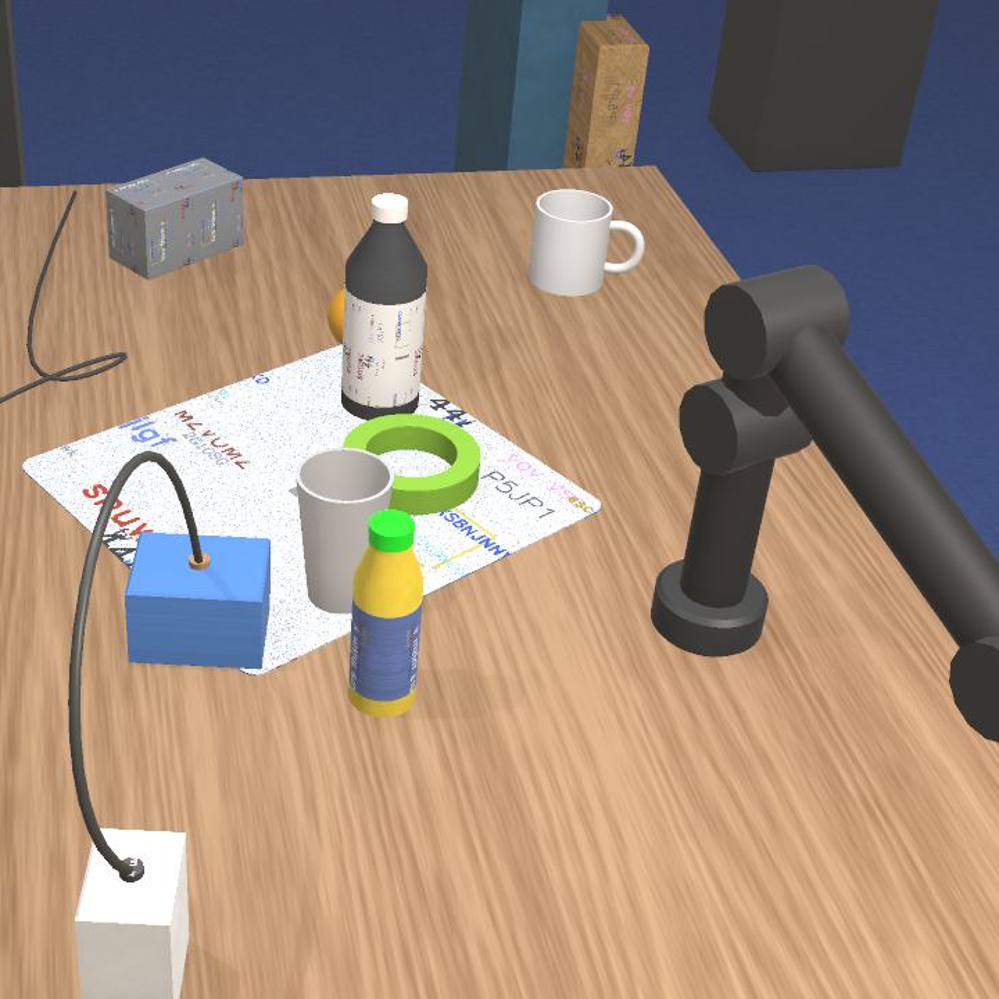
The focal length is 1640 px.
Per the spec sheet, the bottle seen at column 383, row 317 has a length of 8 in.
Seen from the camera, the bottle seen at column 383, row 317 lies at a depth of 56 in.
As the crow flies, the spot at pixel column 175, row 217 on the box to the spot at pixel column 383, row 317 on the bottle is 14 in.
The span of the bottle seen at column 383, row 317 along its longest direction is 8 in.
